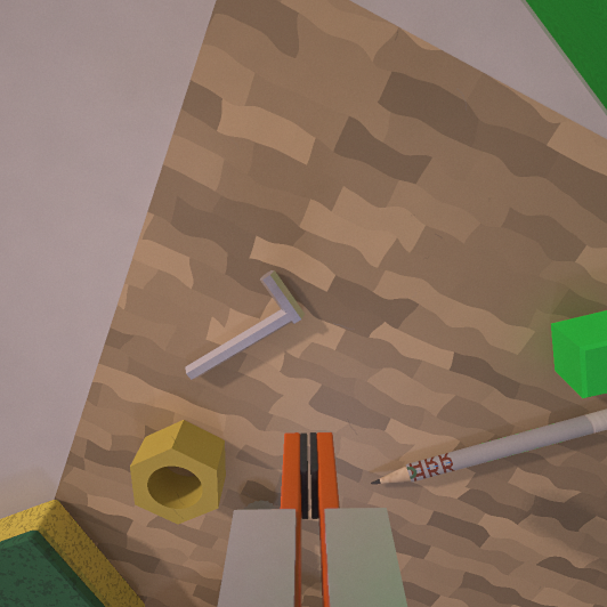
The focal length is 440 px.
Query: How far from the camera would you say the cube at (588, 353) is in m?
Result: 0.169 meters.
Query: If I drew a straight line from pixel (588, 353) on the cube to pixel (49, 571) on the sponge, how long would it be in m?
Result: 0.259 meters.
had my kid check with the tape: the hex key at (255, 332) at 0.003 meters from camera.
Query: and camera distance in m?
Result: I think there's been a mix-up: it looks like 0.186 meters, not 0.003 meters.
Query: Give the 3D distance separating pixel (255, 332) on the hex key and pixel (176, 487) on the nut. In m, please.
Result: 0.093 meters.
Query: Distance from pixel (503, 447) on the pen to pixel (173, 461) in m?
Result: 0.15 meters.
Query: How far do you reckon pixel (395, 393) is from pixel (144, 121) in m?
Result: 0.154 meters.
